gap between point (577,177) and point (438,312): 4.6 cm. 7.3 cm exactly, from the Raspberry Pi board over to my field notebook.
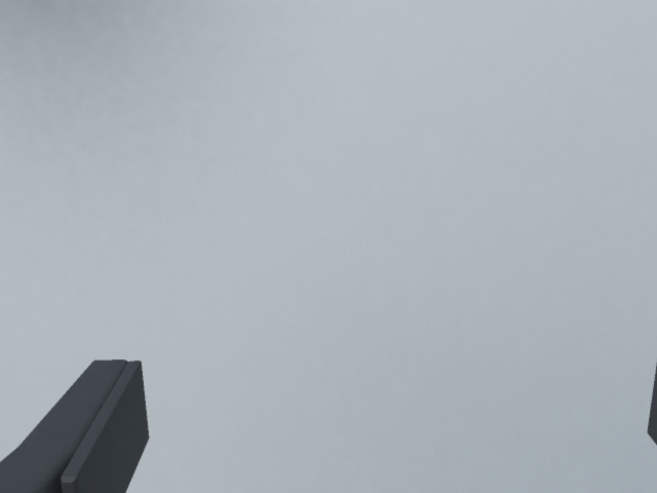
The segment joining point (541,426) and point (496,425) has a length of 1 cm.
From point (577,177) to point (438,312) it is 4.6 cm.
